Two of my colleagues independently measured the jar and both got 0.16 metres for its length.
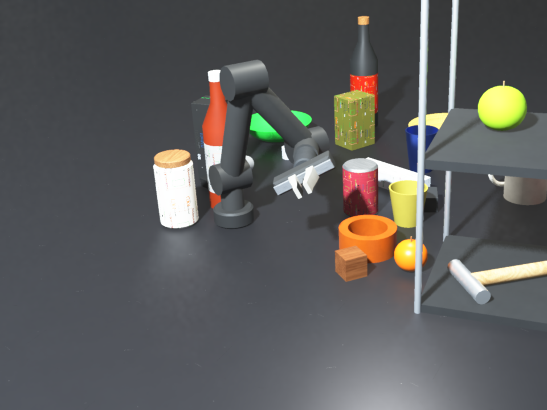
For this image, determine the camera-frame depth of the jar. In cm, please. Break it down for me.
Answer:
Actual size = 16.0 cm (your figure)
Opposite edges: (171, 149), (181, 228)
Size in pixels = √((181 - 171)² + (228 - 149)²) = 80 px
Focal length ≈ 760 px
Distance from the camera = focal length × actual size / size in pixels = 760 × 16.0 / 80 = 152.0 cm
